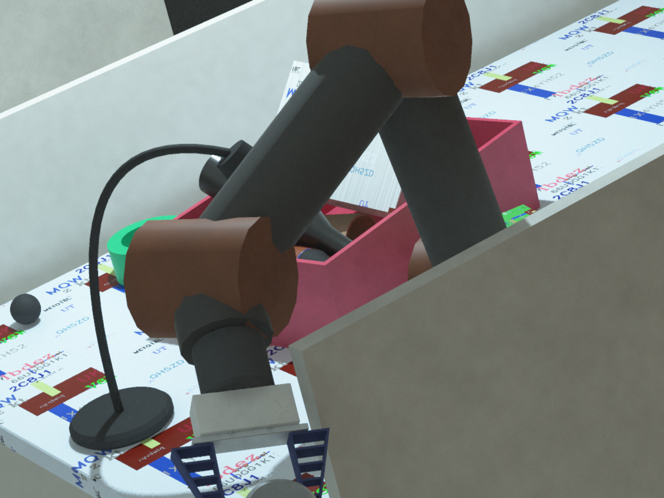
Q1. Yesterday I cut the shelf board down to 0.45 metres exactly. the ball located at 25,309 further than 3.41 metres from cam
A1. No

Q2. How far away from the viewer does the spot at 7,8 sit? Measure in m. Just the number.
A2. 4.23

